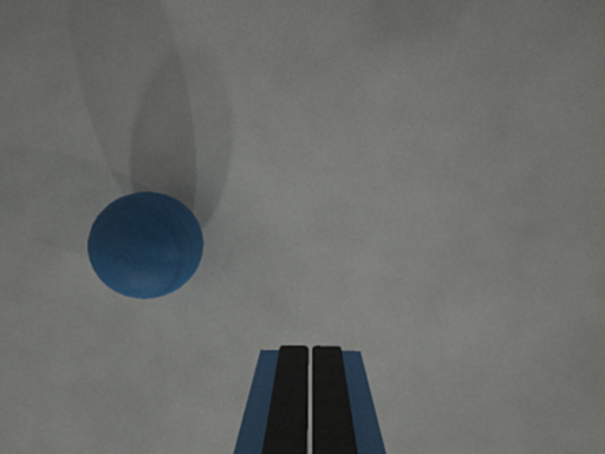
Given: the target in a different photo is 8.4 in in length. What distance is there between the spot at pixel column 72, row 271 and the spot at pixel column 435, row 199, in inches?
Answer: 6.7 in
